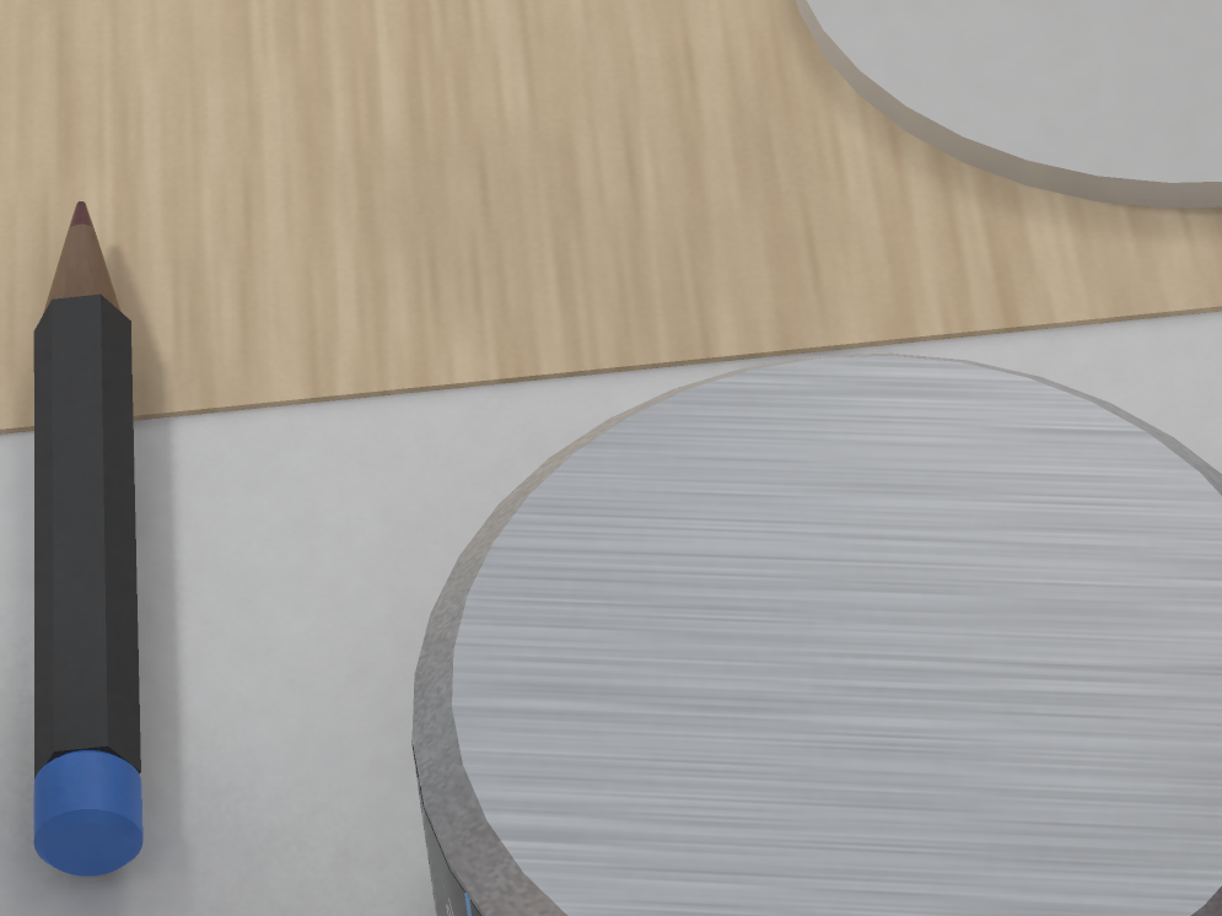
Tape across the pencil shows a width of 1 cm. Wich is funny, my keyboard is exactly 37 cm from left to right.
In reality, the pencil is 1 cm wide.
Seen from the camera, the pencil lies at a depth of 40 cm.
